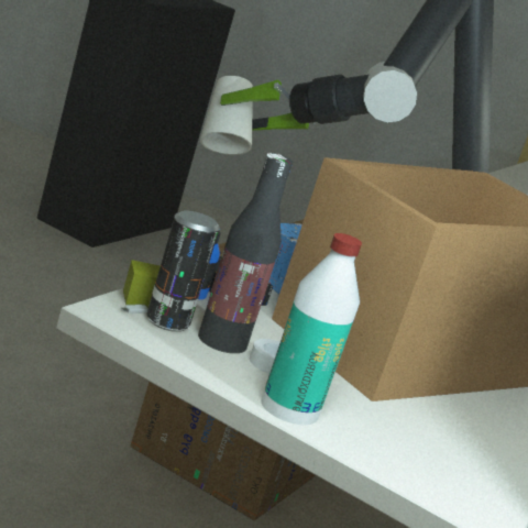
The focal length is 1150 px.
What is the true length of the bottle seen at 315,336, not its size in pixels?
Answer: That's around 207 millimeters.
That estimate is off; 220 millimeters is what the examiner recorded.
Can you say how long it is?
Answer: The stated value is 220 millimeters.
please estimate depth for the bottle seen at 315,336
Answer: 1248 millimeters.
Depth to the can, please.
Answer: The camera is 1383 millimeters from the can.
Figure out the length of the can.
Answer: It's 147 millimeters long.
